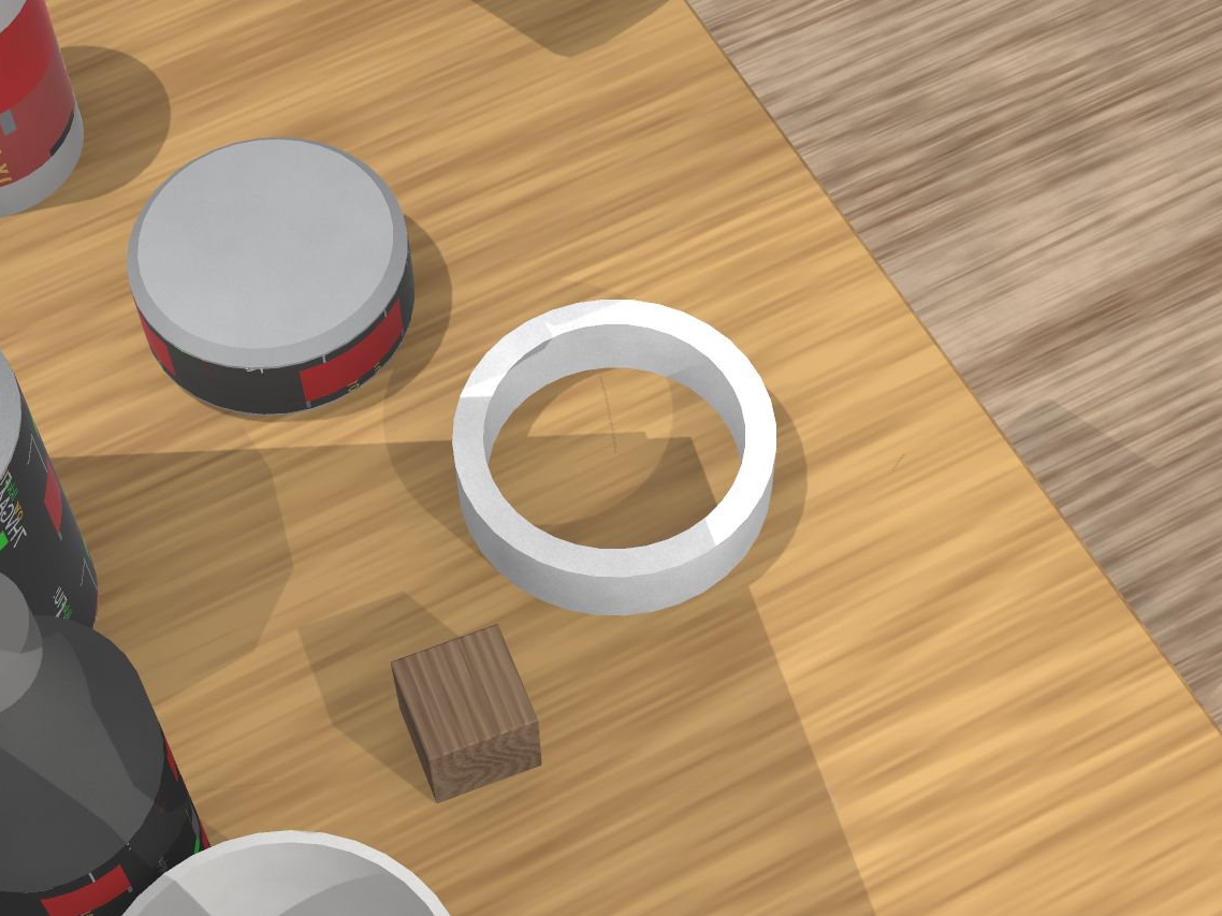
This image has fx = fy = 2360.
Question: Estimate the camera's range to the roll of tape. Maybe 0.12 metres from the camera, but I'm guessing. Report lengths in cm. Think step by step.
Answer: Physical span ≈ 9.2 cm
Opposite edges: (454, 457), (774, 457)
Span in pixels = 774 − 454 = 320 px
Depth = focal length × physical span ÷ span in pixels = 2360 × 9.2 ÷ 320 = 67.8 cm
